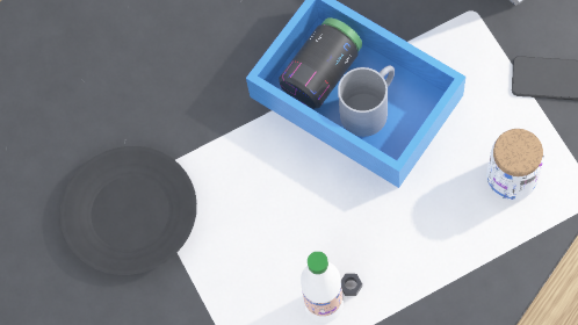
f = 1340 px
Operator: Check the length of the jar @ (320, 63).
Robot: 0.15 metres
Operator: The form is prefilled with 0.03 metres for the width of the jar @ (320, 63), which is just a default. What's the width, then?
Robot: 0.08 metres
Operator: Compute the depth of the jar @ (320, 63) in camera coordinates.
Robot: 2.2 metres
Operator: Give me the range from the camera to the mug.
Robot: 2.26 metres
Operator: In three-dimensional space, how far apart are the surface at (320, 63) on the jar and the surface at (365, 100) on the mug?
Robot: 0.11 metres
